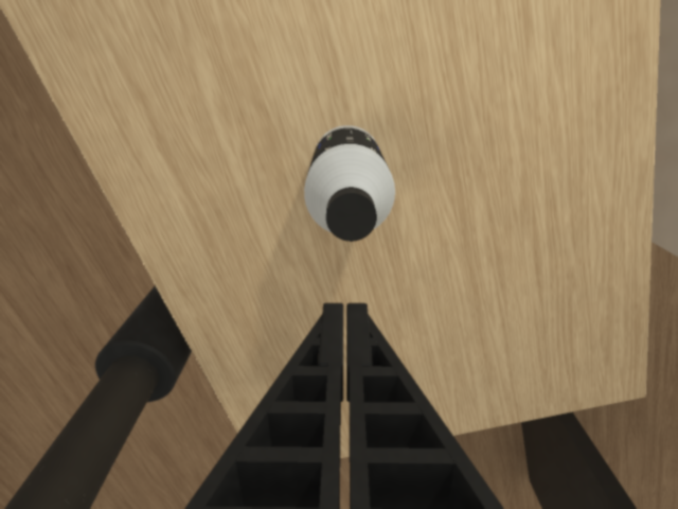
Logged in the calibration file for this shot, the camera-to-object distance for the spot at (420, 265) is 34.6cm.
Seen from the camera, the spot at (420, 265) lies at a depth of 34.6cm.
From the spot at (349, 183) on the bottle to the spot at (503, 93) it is 16cm.
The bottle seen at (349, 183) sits 20.4cm from the camera.
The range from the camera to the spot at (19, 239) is 114.2cm.
